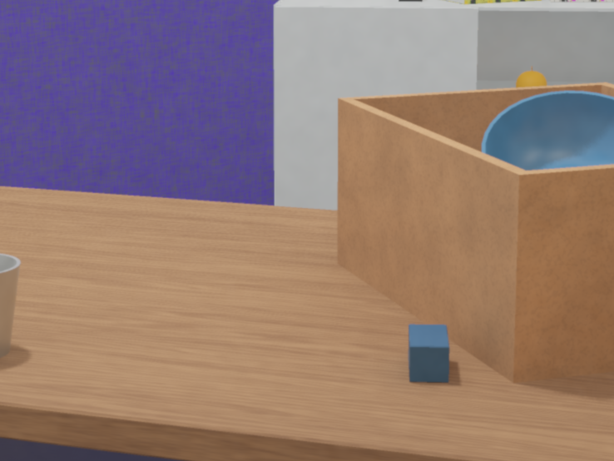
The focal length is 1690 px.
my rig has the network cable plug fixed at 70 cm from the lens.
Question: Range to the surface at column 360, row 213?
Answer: 165 cm

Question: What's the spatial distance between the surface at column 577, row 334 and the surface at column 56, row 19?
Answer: 401 cm

